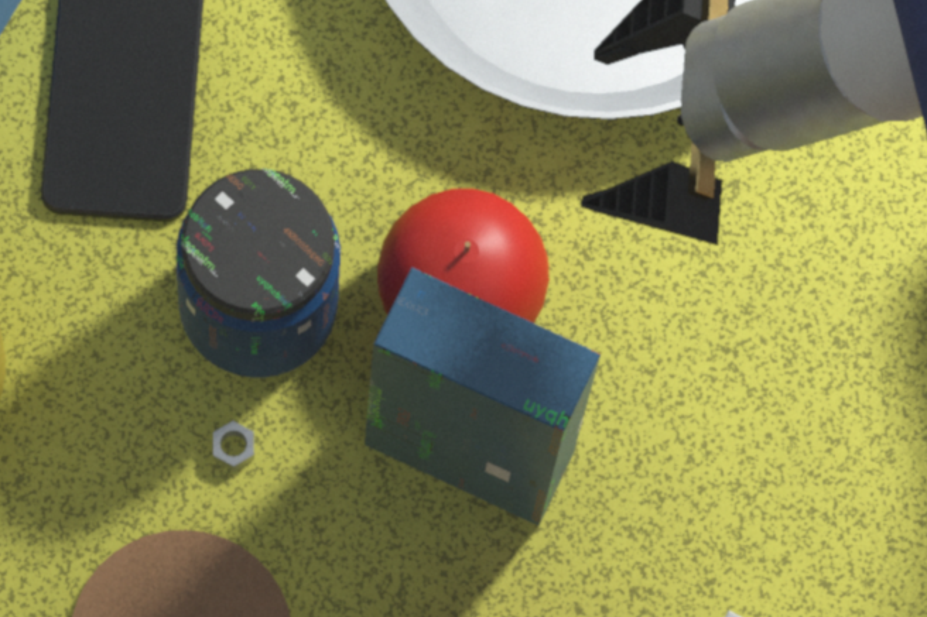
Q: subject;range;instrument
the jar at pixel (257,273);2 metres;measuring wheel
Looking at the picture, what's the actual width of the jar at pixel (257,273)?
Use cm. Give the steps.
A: Depth: about 200.0 cm, as given
Edge pixels: (177, 272), (338, 272)
Size in pixels = 338 - 177 = 161 px
Focal length: about 4320 px
Actual size = depth * size in pixels / focal length = 200.0 * 161 / 4320 = 7.5 cm
